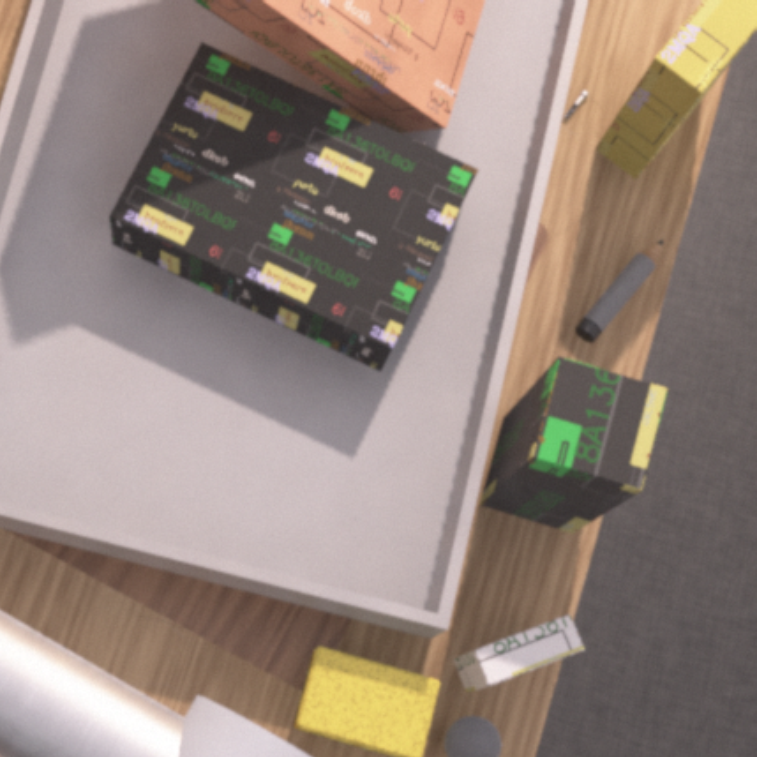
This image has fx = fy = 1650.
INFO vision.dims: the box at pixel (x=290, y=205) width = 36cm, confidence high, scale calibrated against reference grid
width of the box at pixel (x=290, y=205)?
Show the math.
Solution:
Real size ≈ 36.0 cm (given)
Answer: 36.0 cm
